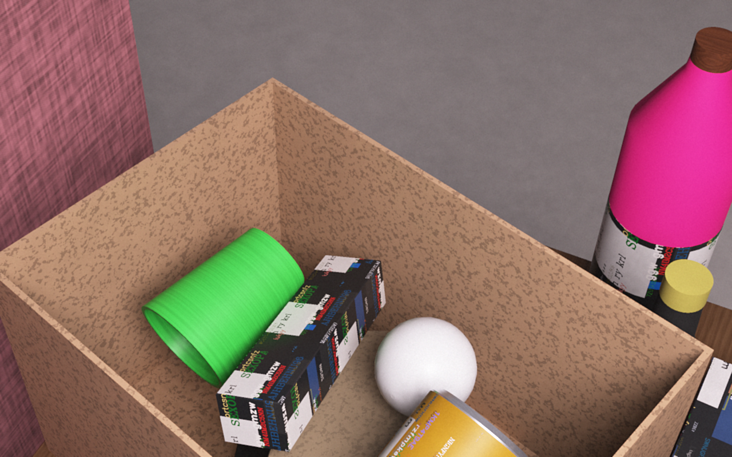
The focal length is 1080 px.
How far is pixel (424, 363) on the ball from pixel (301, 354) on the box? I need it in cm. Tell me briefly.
It comes to 8.5 cm.

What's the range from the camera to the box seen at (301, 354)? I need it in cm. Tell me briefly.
Estimated at 70.9 cm.

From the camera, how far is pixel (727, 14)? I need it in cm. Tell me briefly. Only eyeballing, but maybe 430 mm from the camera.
240.2 cm from the camera.

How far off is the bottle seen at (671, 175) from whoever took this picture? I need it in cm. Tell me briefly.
Maybe 75.5 cm.

